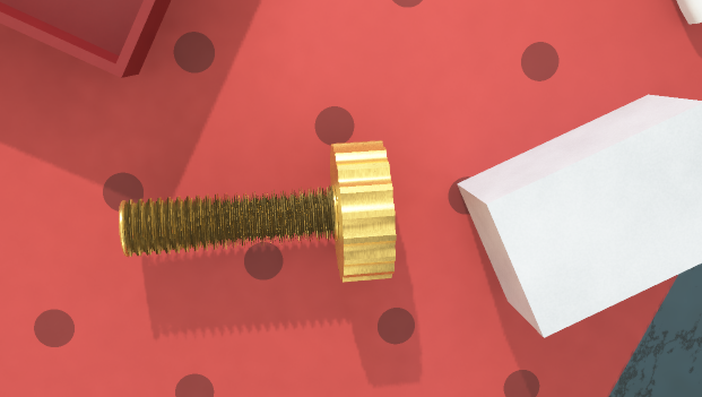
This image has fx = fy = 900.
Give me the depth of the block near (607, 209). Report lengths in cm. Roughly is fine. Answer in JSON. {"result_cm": 30}
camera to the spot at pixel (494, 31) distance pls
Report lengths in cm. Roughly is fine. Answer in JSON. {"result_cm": 33}
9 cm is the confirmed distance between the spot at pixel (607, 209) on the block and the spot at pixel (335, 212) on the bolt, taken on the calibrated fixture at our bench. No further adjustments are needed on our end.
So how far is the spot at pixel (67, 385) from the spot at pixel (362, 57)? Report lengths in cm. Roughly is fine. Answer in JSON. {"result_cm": 16}
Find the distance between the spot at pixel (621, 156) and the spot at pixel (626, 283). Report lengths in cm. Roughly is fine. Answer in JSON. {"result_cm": 4}
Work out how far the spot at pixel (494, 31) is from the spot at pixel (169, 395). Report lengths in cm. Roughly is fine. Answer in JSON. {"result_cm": 18}
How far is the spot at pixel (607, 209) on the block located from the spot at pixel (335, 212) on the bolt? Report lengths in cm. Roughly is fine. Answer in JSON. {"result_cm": 9}
